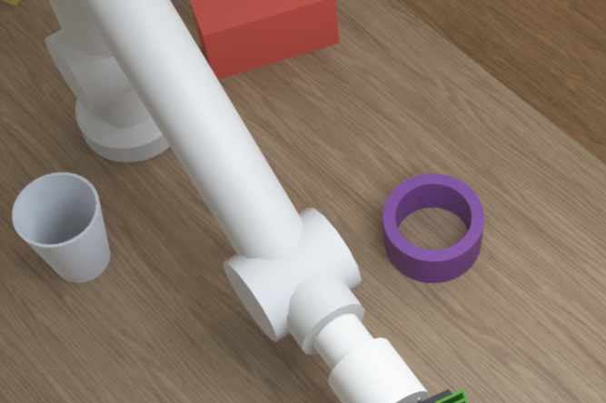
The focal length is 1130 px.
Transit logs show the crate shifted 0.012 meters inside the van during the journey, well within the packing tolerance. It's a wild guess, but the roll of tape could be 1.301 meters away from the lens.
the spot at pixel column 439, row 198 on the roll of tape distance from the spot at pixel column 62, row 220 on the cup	0.384 meters.
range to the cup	1.148 meters.
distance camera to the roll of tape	1.167 meters.
